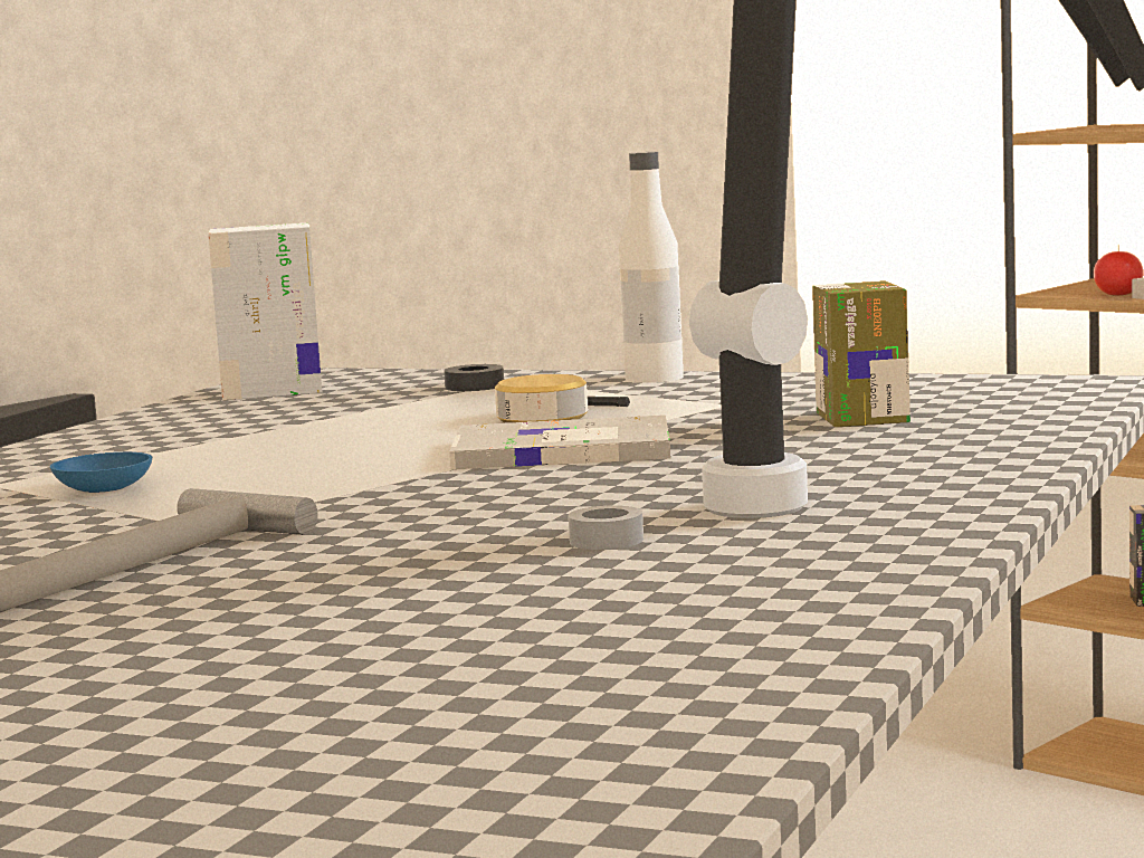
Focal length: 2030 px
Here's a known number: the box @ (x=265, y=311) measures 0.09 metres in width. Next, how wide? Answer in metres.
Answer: 0.09
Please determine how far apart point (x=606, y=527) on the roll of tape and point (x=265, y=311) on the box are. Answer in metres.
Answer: 0.74
